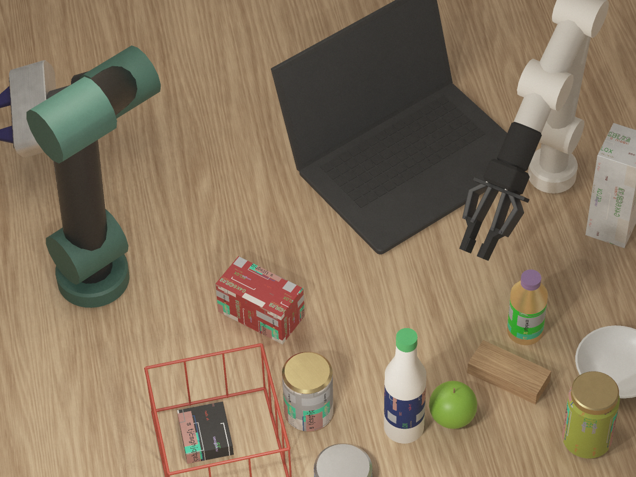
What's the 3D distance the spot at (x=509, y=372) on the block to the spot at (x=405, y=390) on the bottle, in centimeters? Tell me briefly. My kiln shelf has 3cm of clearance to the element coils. The distance is about 22cm.
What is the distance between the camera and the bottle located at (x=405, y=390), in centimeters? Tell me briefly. Around 265cm.
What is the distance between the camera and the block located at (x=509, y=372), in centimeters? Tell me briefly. About 281cm from the camera.
